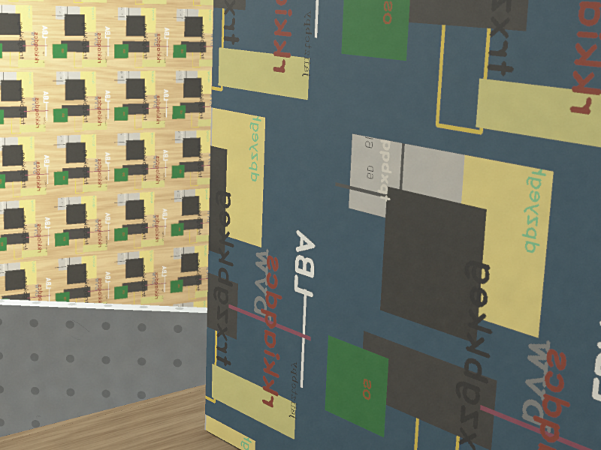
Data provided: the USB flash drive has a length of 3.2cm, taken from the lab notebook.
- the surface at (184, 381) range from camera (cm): 126.4
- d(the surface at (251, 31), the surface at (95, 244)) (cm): 252.5
